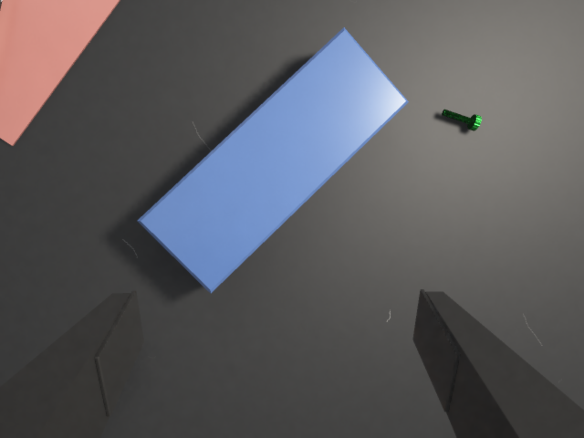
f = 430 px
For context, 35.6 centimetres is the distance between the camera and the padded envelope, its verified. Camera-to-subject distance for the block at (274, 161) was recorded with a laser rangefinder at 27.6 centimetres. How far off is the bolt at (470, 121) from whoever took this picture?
~33.1 centimetres
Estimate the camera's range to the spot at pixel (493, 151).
~34.3 centimetres
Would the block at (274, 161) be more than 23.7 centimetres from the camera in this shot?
yep
